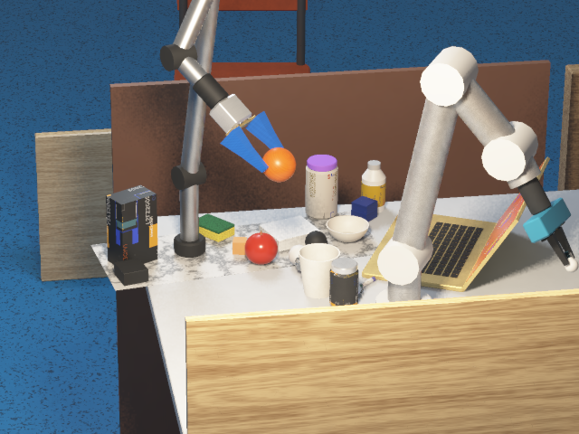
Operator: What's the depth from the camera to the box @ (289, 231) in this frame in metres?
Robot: 5.2
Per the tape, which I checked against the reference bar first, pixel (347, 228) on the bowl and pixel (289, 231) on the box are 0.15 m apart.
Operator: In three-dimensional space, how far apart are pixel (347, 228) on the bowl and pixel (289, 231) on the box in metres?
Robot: 0.15
